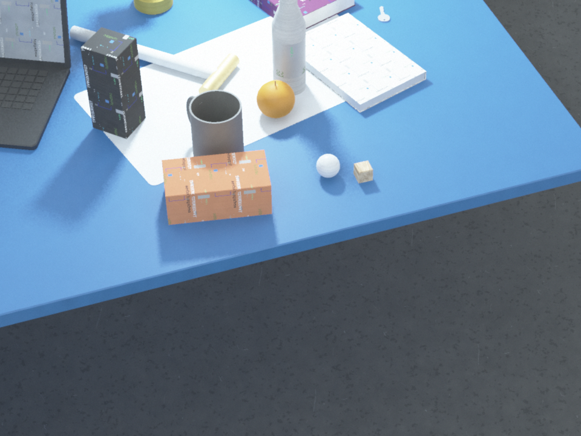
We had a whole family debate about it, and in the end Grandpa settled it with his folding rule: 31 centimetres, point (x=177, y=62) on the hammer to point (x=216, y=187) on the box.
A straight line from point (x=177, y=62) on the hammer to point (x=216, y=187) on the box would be 31 centimetres long.
